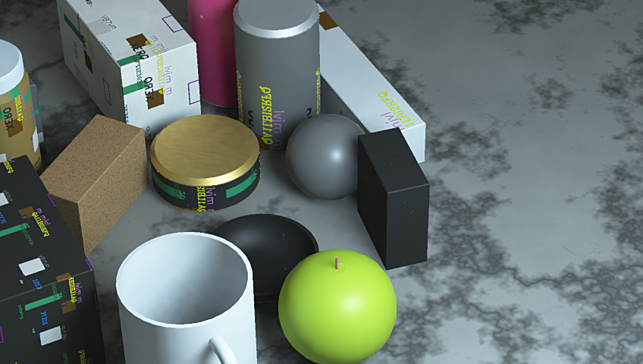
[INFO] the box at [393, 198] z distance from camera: 4.2 feet
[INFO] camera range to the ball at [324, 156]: 4.4 feet
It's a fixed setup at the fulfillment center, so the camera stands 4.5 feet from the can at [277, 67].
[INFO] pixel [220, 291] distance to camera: 4.1 feet
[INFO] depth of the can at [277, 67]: 4.5 feet
